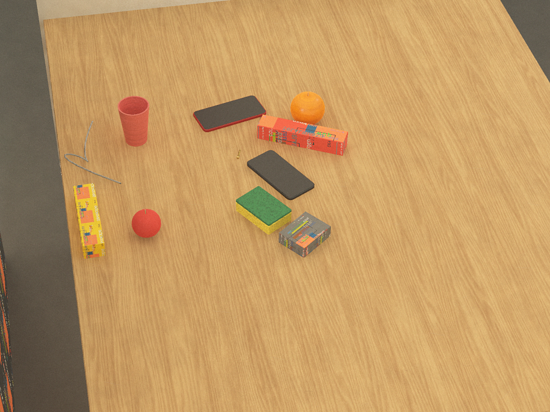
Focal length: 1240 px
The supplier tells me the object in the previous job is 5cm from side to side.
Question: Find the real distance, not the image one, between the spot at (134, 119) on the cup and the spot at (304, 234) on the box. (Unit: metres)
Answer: 0.48 metres

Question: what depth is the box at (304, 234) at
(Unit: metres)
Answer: 2.52 metres

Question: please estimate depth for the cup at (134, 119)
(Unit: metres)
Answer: 2.69 metres

